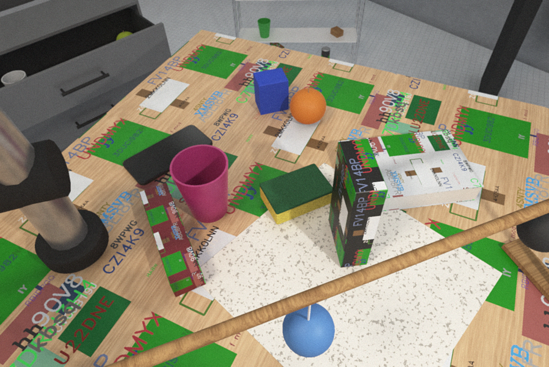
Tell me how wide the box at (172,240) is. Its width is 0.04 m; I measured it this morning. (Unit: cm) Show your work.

Actual size ≈ 4.0 cm, as given
No estimate is needed, so the answer is 4.0 cm.
